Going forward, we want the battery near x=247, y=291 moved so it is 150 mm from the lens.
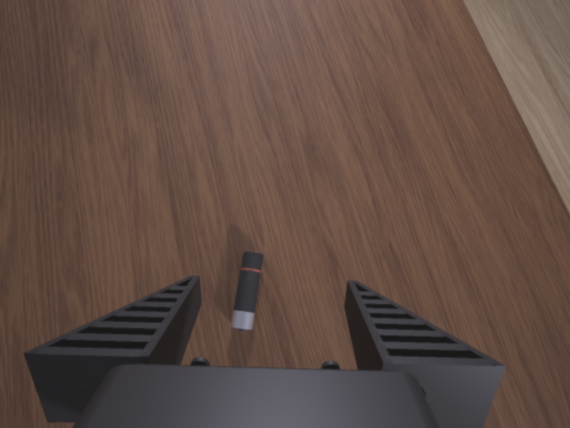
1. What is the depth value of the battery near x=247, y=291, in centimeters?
About 20.3 cm
